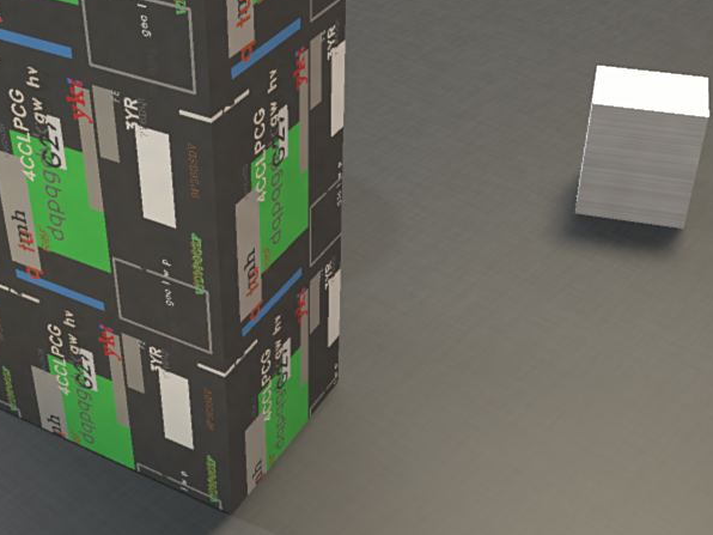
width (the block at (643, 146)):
0.041m
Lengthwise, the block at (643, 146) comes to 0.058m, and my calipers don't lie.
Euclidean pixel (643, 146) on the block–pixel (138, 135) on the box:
0.235m
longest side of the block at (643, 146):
0.058m
